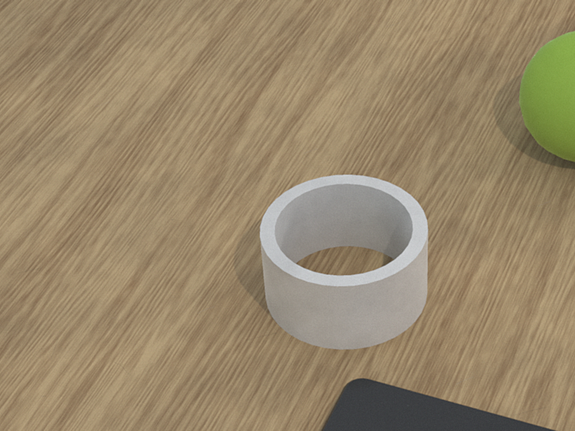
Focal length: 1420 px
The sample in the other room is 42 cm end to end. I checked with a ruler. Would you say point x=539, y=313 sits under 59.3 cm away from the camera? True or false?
False.

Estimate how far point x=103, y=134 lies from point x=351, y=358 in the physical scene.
approx 26.1 cm

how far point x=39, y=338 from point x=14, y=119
Just about 21.2 cm.

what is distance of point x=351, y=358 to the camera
77.3 cm or so.

